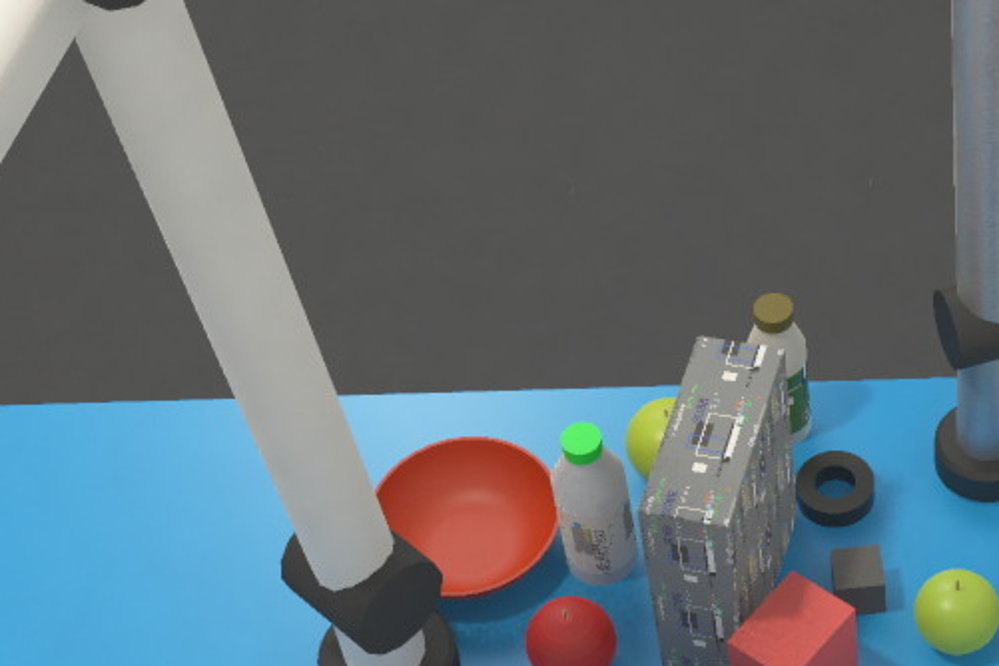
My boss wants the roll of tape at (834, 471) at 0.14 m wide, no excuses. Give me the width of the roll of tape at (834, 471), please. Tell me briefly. Maybe 0.06 m.
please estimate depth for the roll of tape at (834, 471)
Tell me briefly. 1.95 m.
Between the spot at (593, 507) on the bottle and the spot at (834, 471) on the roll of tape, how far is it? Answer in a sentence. My estimate is 0.22 m.
